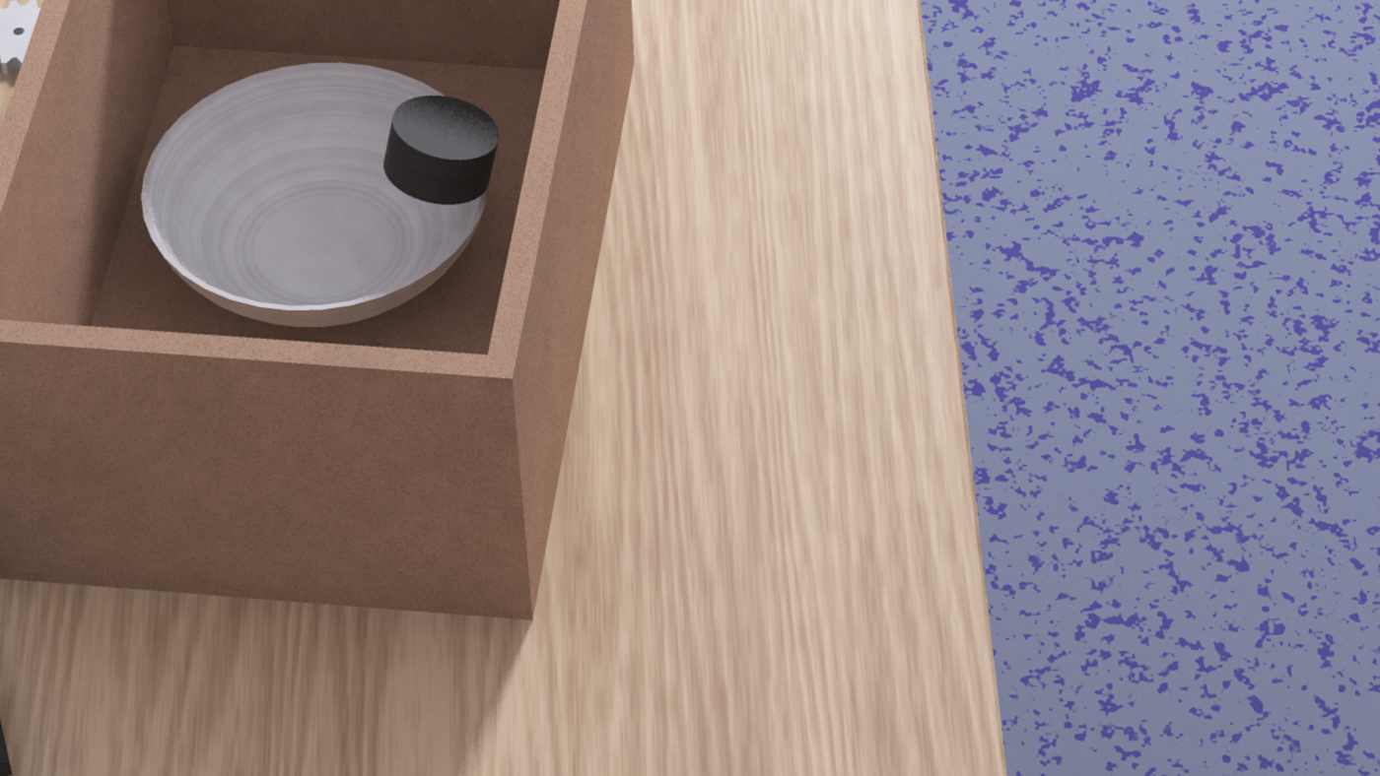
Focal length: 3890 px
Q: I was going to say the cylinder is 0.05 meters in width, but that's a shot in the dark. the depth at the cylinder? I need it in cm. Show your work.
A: True size ≈ 5.3 cm
Edge pixels: (388, 138), (493, 161)
Apparent size = √((493 − 388)² + (161 − 138)²) = 107 px
Depth = focal length × true size ÷ apparent size = 3890 × 5.3 ÷ 107 = 192.7 cm
